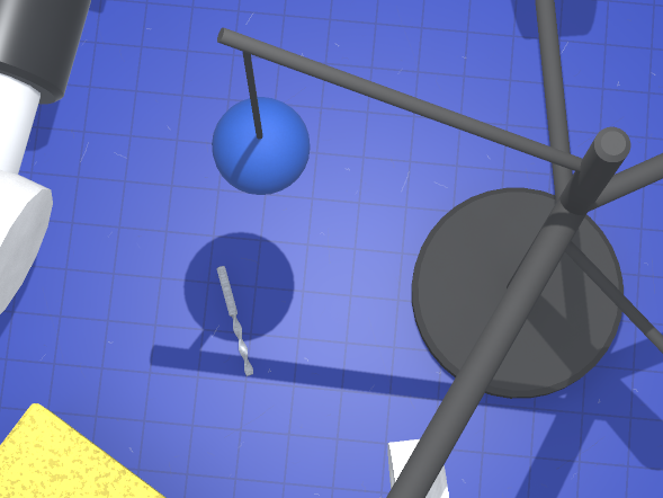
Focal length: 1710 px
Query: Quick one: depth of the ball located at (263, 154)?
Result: about 676 mm
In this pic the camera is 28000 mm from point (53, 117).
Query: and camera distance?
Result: I think there's been a mix-up: it looks like 897 mm, not 28000 mm.
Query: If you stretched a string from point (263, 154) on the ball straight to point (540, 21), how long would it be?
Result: about 125 mm
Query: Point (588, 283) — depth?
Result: about 866 mm
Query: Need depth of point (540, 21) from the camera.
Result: about 691 mm
